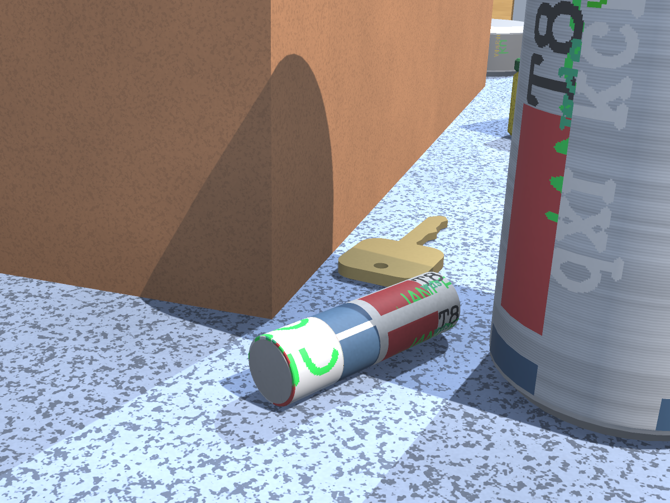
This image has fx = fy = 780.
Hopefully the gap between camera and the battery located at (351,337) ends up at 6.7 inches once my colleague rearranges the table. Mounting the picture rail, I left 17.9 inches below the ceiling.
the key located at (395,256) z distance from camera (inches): 8.6
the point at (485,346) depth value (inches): 6.9
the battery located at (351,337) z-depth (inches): 6.1
